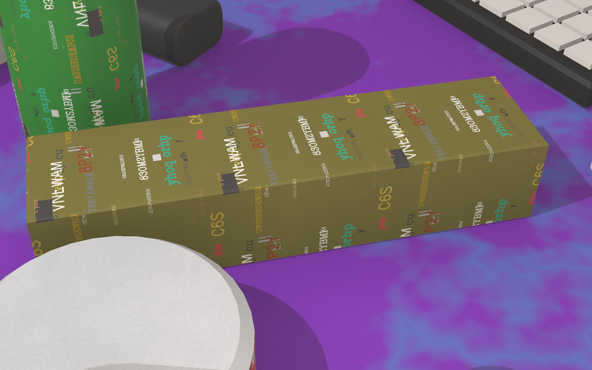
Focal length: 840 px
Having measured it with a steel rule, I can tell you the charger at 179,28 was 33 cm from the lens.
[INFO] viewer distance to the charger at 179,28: 33 cm.
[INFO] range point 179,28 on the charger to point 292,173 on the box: 11.3 cm.
